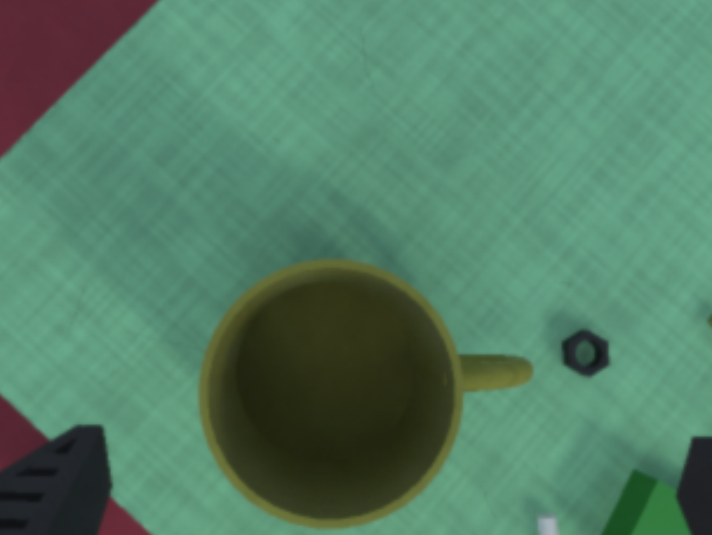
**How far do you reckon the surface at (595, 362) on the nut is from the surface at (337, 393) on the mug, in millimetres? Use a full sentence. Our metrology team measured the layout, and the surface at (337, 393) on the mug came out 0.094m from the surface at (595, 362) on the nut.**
In the real scene, the surface at (595, 362) on the nut and the surface at (337, 393) on the mug are separated by 94 millimeters, point to point.

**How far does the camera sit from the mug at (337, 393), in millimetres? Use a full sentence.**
Relative to the camera, the mug at (337, 393) sits at a depth of 279 millimeters.

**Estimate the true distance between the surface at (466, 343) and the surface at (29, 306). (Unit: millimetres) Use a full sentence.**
From the surface at (466, 343) to the surface at (29, 306) it is 157 millimeters.

